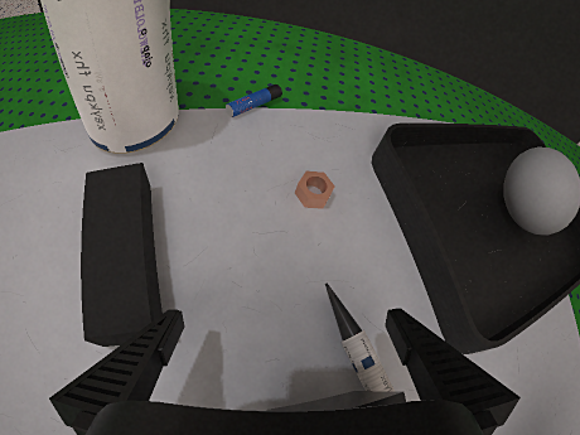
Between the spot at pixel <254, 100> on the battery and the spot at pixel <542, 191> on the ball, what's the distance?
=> 21 centimetres.
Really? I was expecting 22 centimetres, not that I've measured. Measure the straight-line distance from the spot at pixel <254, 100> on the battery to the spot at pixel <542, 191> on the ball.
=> 21 centimetres.
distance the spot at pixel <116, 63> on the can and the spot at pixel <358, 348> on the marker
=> 17.7 centimetres.
